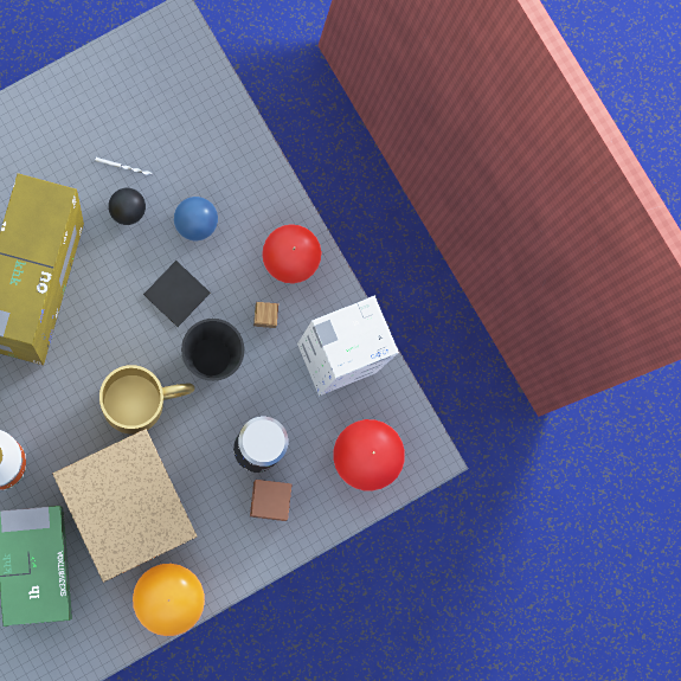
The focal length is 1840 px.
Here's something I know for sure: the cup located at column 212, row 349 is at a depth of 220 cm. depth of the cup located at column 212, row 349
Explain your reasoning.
Depth = 220.0 cm (given)
Answer: 220.0 cm
